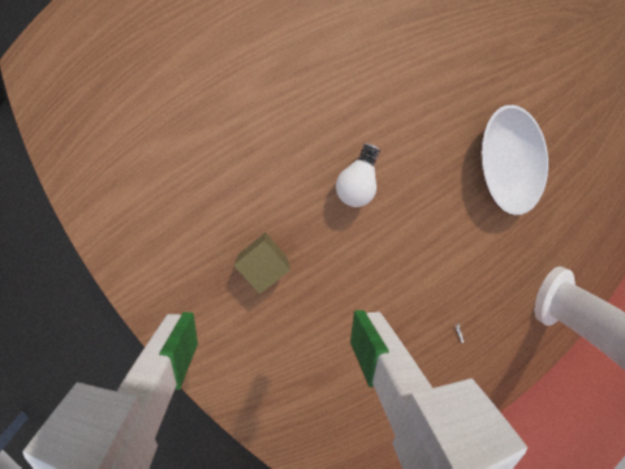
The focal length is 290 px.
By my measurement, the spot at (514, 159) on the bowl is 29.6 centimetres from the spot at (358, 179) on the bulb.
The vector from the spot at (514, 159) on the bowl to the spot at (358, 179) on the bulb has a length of 29.6 centimetres.
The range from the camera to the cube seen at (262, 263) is 31.7 centimetres.
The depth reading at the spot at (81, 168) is 30 centimetres.
